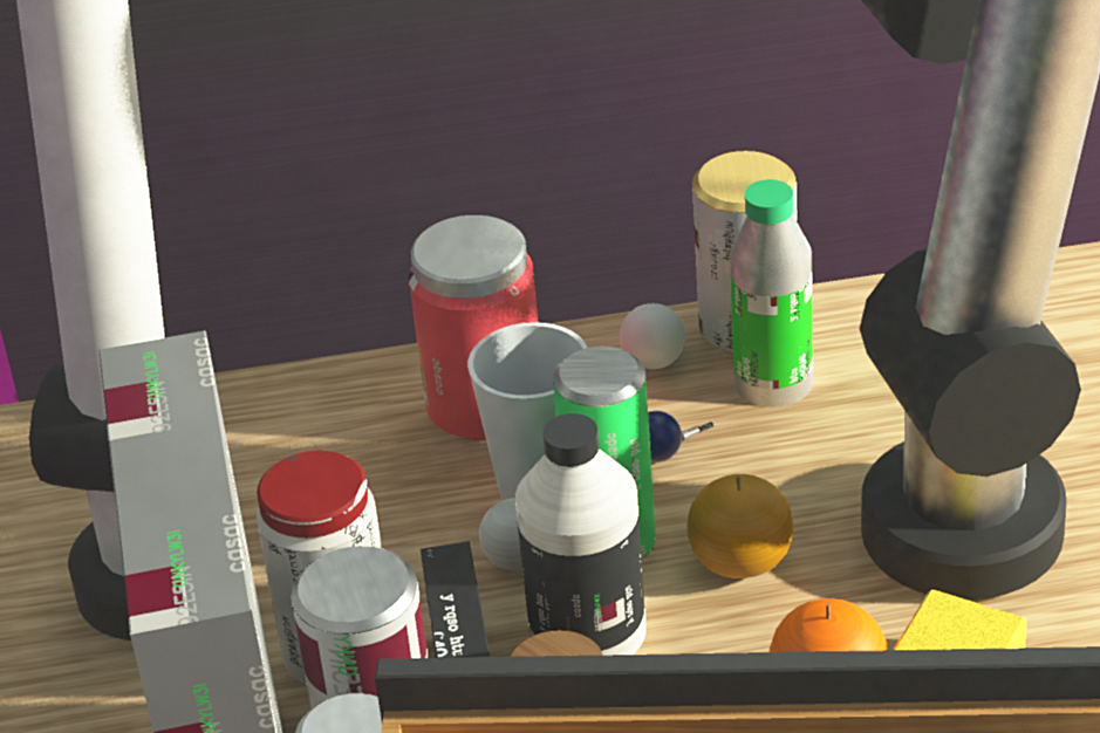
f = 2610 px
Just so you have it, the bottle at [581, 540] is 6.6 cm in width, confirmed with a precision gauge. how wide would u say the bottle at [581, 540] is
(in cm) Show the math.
True size = 6.6 cm (your figure)
So the width is 6.6 cm.
